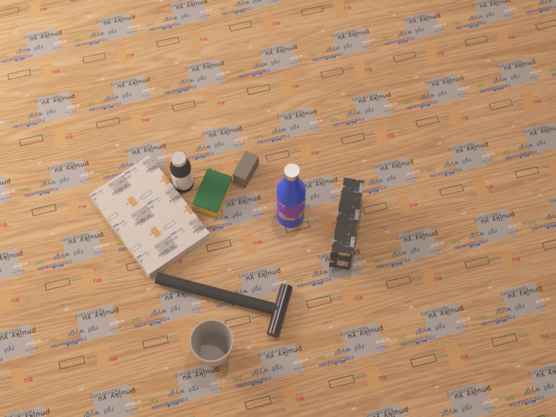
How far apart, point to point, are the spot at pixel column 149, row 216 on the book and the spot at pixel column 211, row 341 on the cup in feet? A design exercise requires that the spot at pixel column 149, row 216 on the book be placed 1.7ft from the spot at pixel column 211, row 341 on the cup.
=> roughly 1ft
